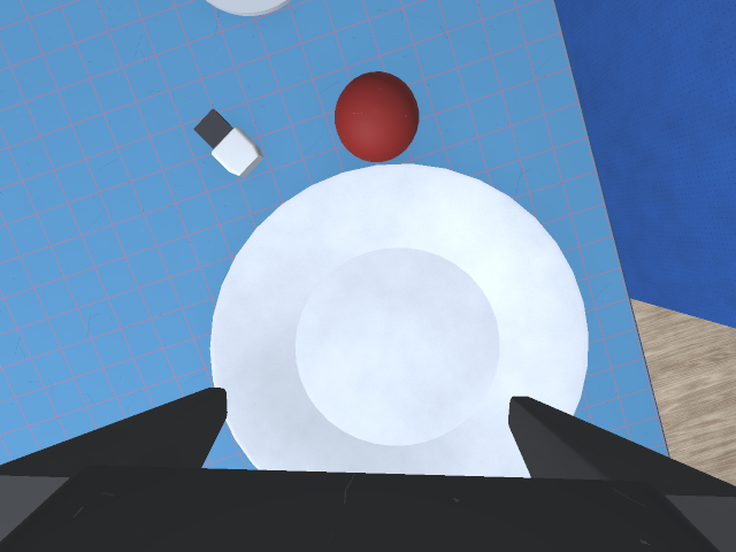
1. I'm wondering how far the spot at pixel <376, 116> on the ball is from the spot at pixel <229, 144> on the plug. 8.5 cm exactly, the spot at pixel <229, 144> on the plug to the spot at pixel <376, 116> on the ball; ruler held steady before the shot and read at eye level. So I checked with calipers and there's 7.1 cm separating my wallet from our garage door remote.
It comes to 8.5 cm.
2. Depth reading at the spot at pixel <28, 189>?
That's 23.6 cm.
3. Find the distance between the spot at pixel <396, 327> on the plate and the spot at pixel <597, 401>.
It comes to 13.6 cm.
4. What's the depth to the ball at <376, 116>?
19 cm.
